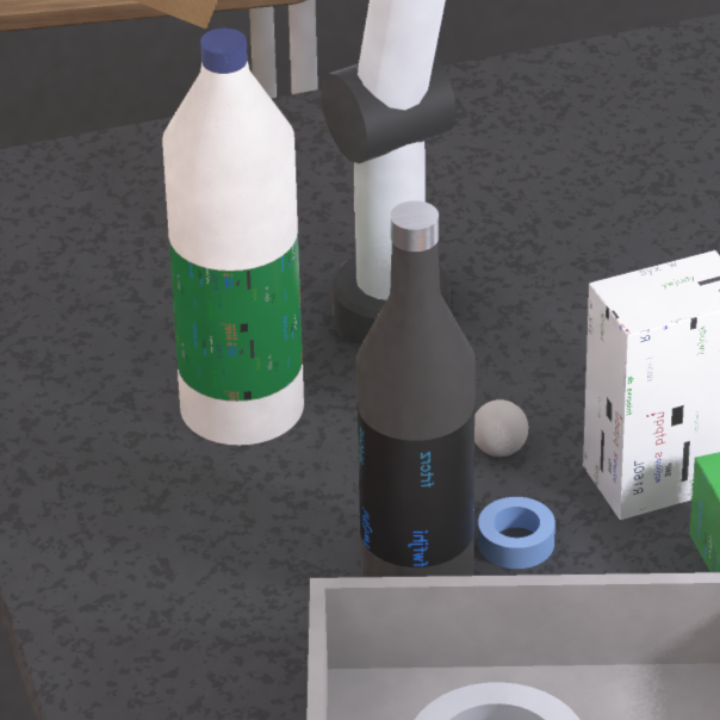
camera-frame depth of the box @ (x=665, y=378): 2.28 m
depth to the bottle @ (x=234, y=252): 2.29 m
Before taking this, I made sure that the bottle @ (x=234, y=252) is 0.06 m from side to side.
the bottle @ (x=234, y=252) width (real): 0.06 m
